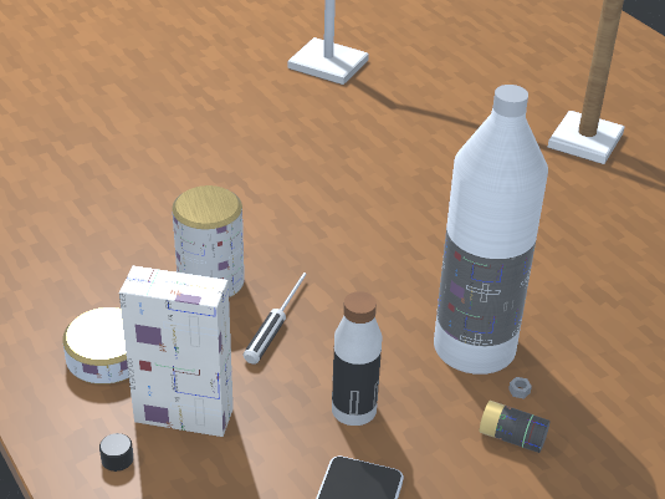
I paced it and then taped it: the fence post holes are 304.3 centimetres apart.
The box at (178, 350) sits 107 centimetres from the camera.
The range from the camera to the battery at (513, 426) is 111.7 centimetres.
